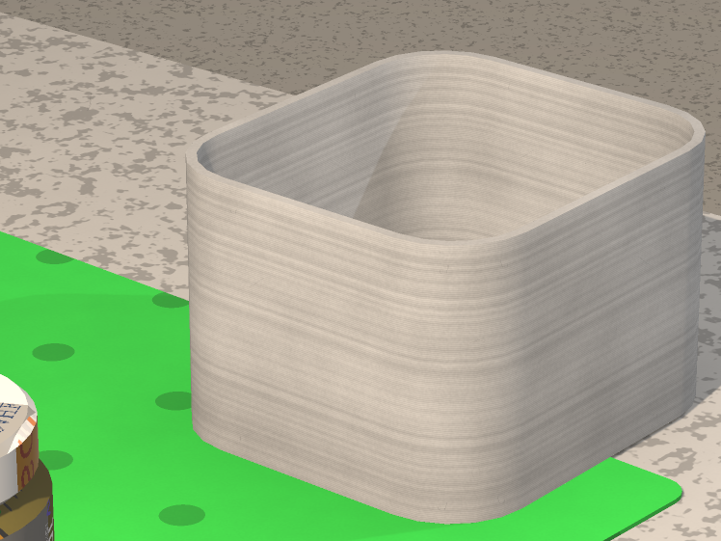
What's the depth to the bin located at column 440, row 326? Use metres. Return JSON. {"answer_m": 1.024}
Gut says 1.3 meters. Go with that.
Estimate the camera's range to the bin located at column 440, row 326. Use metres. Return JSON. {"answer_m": 1.024}
